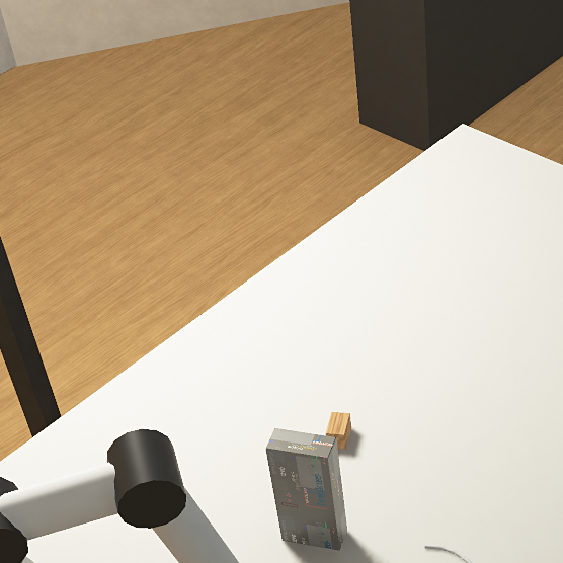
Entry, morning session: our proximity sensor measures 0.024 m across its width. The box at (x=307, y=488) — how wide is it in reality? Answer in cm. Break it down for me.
Depth ≈ 164.5 cm
Endpoints: (274, 493), (341, 485)
Size in pixels = sqrt((341 - 274)^2 + (493 - 485)^2) = 67 px
Focal length ≈ 1310 px
True size = depth * size in pixels / focal length = 164.5 * 67 / 1310 = 8.4 cm
